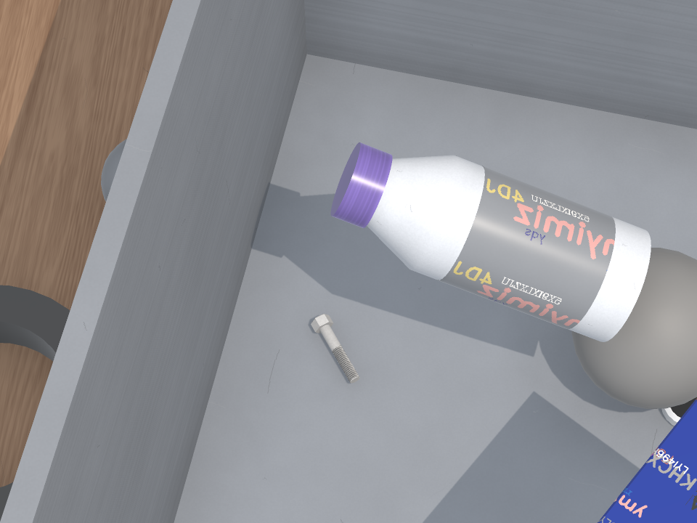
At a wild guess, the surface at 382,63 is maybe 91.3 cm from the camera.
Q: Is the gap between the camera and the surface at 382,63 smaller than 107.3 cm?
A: yes
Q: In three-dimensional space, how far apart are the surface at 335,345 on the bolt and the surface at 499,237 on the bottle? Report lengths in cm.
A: 12.7 cm
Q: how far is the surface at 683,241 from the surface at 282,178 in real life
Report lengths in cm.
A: 18.3 cm
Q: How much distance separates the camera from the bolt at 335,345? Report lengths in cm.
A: 71.5 cm
